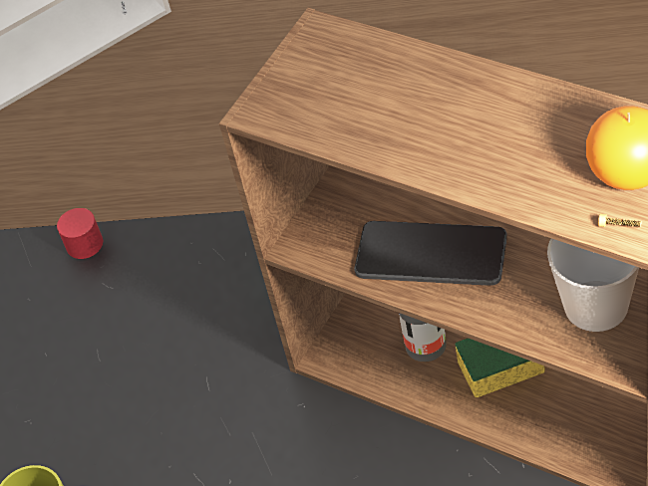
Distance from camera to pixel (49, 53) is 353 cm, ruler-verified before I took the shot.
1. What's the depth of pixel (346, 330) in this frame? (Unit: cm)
Around 198 cm.
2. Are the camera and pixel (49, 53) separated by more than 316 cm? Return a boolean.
True
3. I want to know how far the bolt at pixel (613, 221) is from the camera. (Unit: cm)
Around 146 cm.
